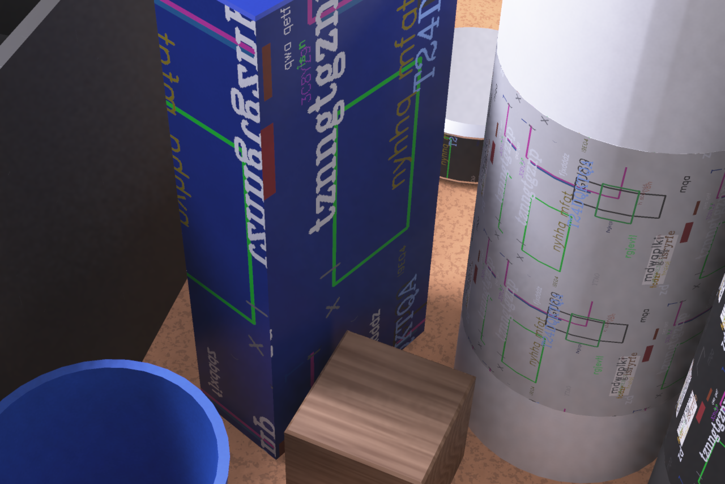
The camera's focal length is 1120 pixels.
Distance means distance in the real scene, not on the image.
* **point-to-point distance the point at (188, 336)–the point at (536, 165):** 7.4 in.
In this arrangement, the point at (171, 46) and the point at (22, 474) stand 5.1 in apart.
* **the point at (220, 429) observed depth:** 11.9 in.
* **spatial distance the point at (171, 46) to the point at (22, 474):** 5.1 in.
